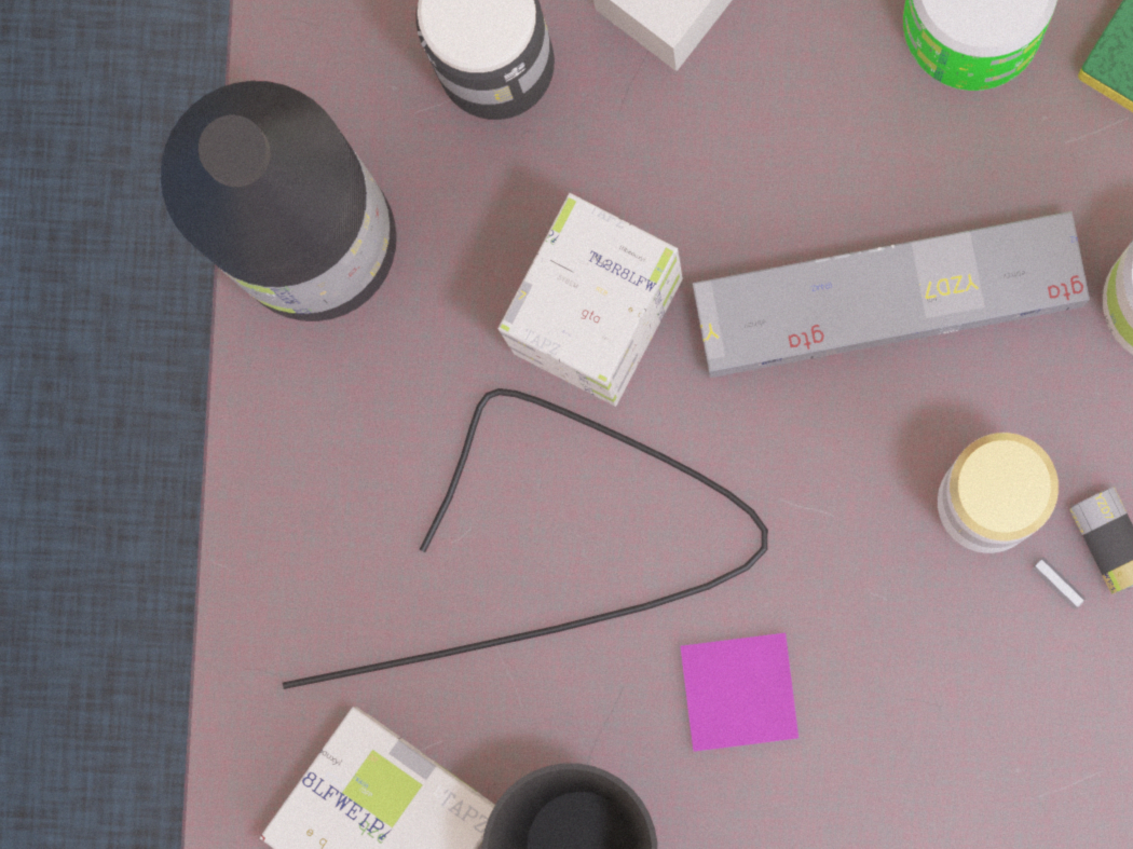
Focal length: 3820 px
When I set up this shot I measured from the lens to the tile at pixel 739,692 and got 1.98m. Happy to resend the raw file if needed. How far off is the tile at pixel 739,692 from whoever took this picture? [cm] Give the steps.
Depth = 198.0 cm, as given
No estimate is needed, so the answer is 198.0 cm.
